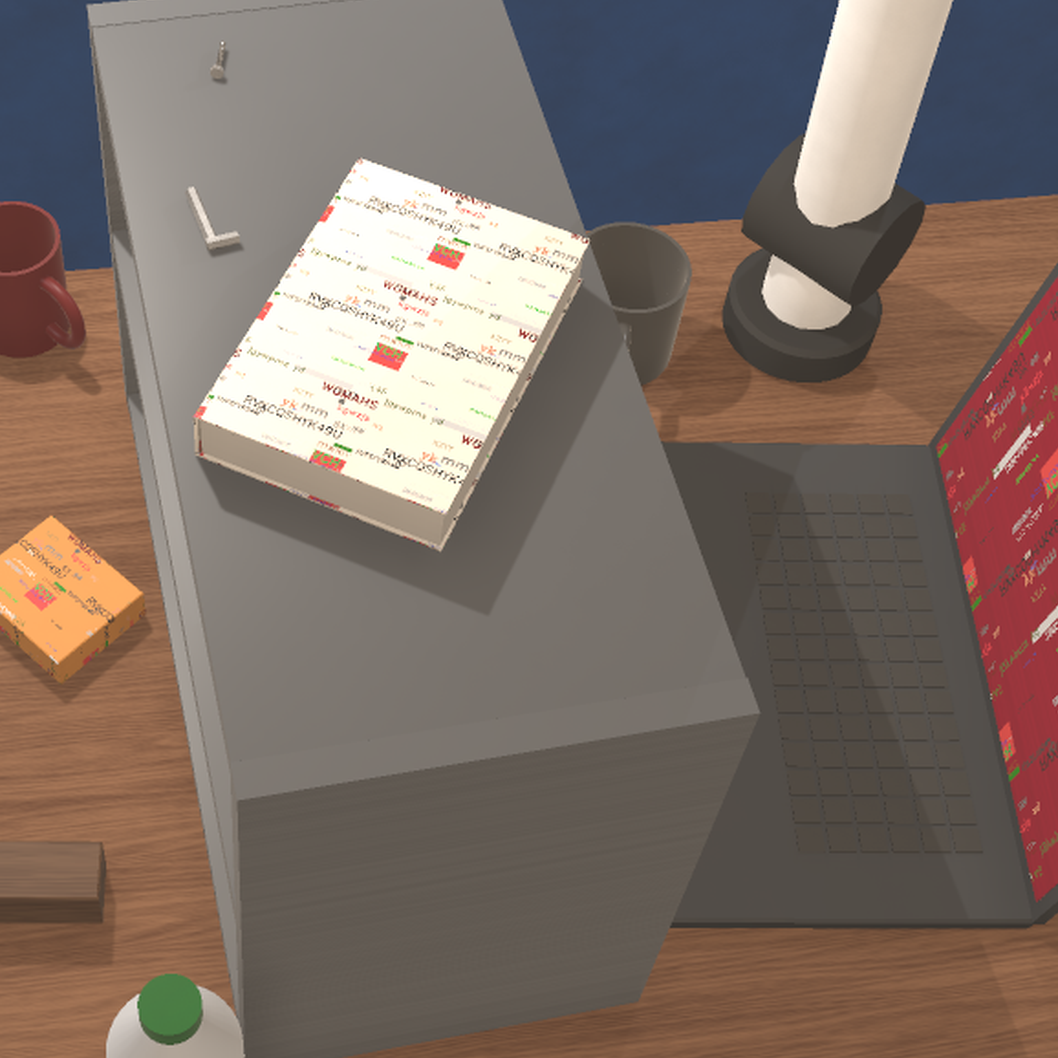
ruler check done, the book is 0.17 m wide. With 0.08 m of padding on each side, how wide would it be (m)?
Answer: 0.33 m
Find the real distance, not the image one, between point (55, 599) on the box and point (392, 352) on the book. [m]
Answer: roughly 0.54 m
